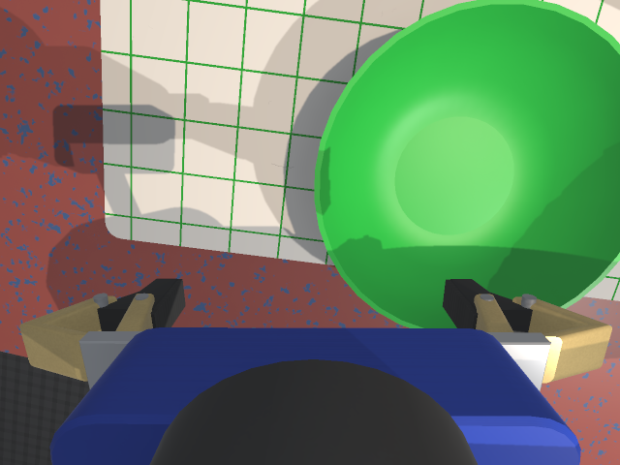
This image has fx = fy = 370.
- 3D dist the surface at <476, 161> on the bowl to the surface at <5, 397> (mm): 1747
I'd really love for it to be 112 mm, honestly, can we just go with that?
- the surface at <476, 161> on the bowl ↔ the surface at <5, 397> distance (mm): 1747
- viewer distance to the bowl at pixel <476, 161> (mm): 238
